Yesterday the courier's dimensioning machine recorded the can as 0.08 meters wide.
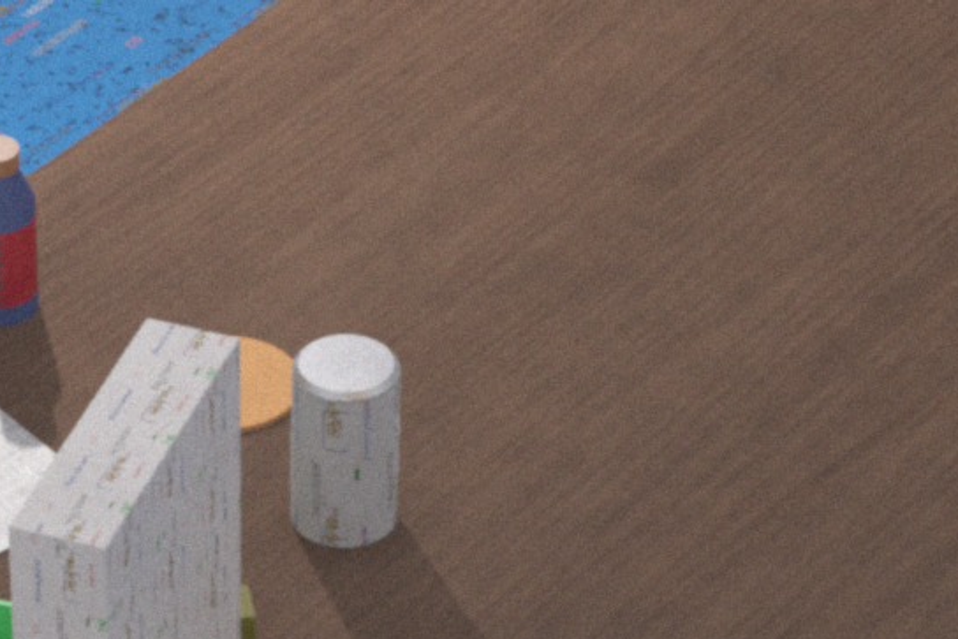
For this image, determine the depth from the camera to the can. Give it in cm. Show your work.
Actual size = 8.0 cm (your figure)
Edges: (291, 441), (398, 441)
Size in pixels = 398 − 291 = 107 px
Focal length ≈ 4940 px
Depth = focal length × actual size / size in pixels = 4940 × 8.0 / 107 = 369.3 cm
